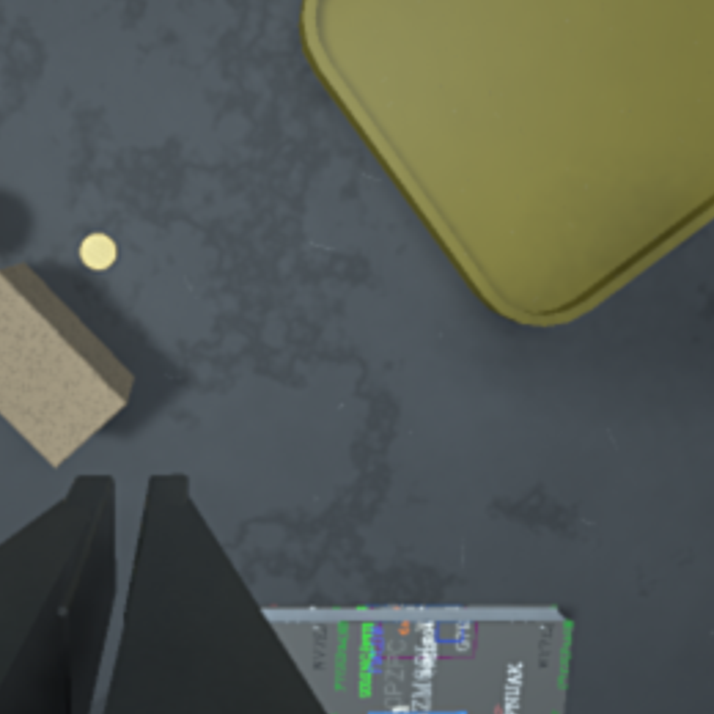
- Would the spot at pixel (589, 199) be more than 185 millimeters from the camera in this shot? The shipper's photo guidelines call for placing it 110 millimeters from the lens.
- Yes
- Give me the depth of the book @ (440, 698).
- About 401 millimeters
